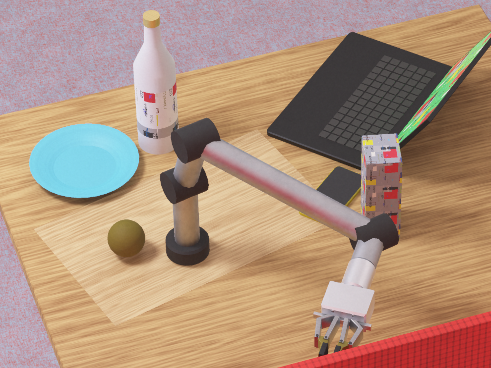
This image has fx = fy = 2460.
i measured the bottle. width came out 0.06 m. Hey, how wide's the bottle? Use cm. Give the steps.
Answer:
Actual size ~ 6.0 cm (given)
Answer: 6.0 cm
